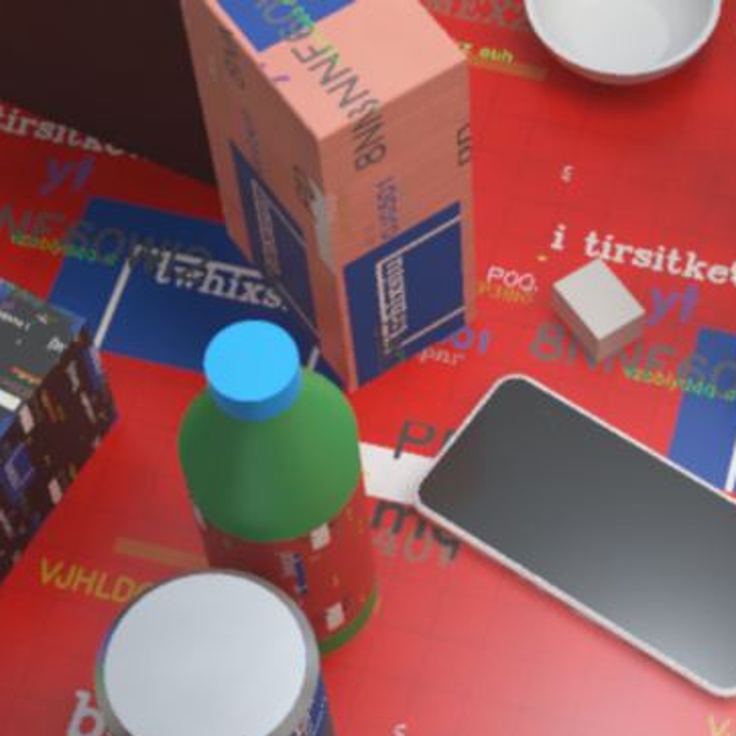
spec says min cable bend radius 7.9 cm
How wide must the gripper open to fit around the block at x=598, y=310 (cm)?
3.6 cm.
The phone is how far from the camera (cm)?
86.7 cm.
